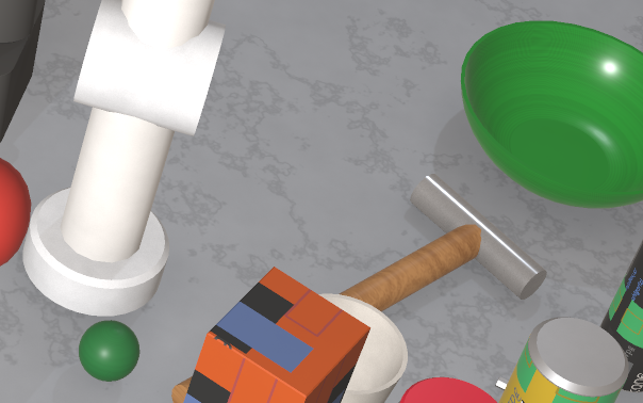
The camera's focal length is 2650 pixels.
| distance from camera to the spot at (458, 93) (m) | 2 |
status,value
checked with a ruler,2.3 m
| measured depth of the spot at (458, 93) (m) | 2.3 |
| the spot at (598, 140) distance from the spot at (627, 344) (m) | 0.3 |
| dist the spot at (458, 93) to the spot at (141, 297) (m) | 0.4 |
